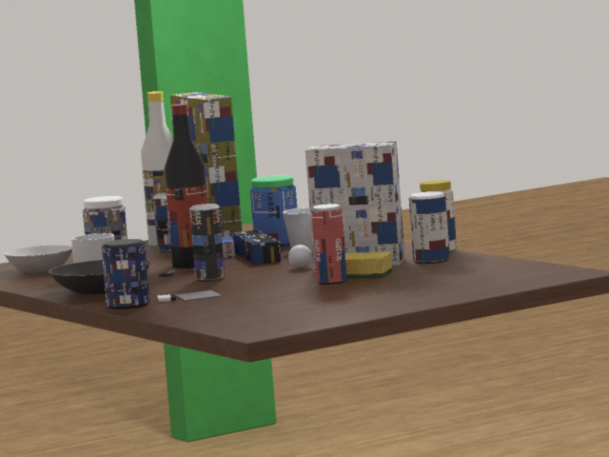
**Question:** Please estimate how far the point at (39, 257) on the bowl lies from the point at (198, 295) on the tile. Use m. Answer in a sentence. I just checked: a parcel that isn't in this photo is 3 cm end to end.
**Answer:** The straight-line distance between the point at (39, 257) on the bowl and the point at (198, 295) on the tile is 0.51 m.

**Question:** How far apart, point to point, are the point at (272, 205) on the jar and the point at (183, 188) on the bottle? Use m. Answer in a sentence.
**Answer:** The straight-line distance between the point at (272, 205) on the jar and the point at (183, 188) on the bottle is 0.25 m.

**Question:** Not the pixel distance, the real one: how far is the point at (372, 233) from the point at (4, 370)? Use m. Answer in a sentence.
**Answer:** Measured in 3D, the distance from the point at (372, 233) to the point at (4, 370) is 3.16 m.

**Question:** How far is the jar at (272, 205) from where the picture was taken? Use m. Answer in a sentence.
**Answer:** In camera coordinates, the jar at (272, 205) has a depth of 4.9 m.

